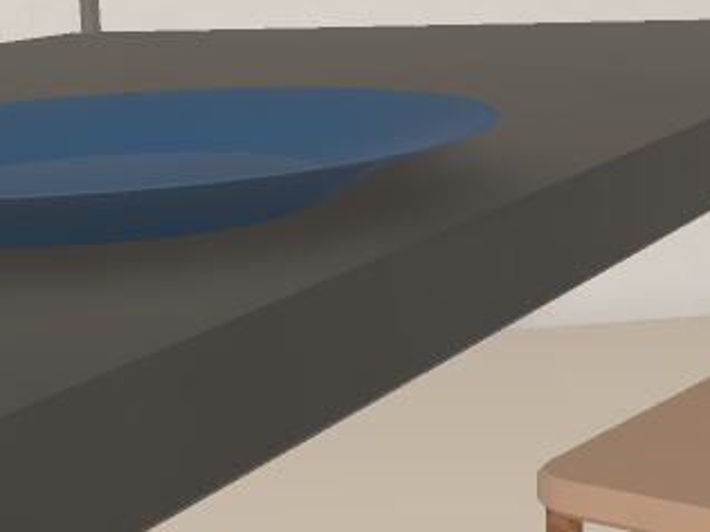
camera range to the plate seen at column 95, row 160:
20 inches
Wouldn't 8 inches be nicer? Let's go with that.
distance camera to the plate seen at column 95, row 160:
20 inches
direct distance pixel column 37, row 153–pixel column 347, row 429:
99 inches
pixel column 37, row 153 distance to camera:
20 inches
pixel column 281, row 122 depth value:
20 inches
